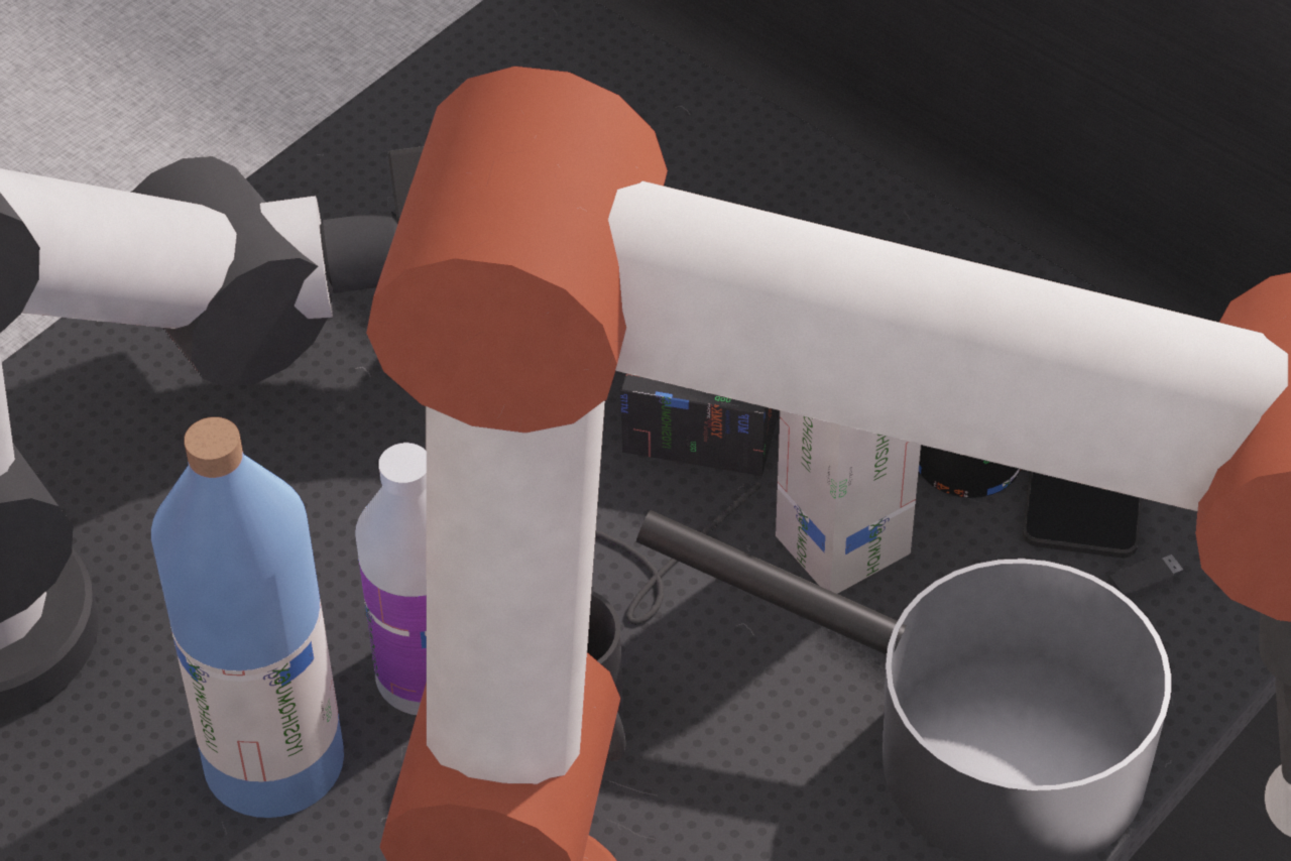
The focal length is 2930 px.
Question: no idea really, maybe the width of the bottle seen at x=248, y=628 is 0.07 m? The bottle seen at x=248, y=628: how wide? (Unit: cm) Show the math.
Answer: Distance from the camera ≈ 168.6 cm
Edge pixels: (173, 633), (318, 600)
Span in the image = √((318 − 173)² + (633 − 600)²) = 149 px
Real span = distance from the camera × span in the image / focal length = 168.6 × 149 / 2930 = 8.6 cm
